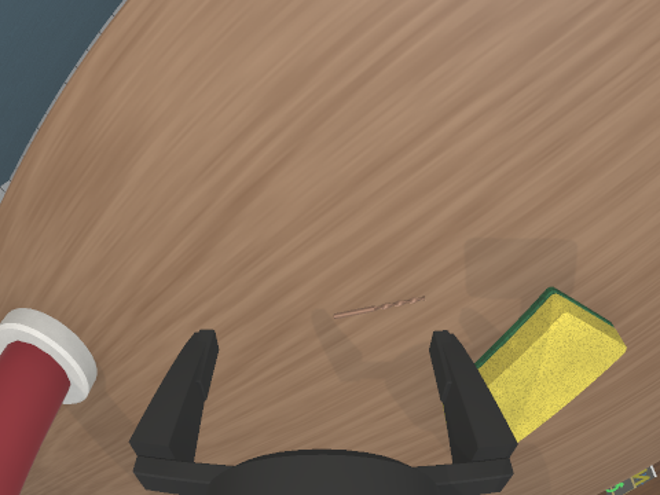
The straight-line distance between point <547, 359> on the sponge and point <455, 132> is 14.7 centimeters.
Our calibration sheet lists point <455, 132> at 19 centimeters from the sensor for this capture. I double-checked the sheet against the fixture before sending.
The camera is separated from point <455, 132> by 19 centimeters.
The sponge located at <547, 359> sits 23.2 centimeters from the camera.
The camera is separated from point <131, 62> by 17.3 centimeters.
